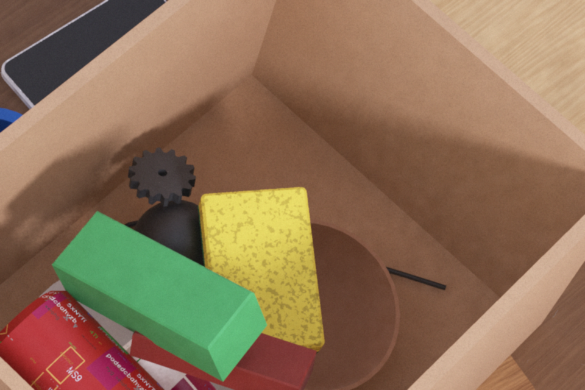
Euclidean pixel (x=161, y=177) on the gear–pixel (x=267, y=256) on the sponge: 0.1 m
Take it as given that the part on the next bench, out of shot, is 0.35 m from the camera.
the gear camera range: 1.5 m
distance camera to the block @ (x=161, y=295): 1.3 m
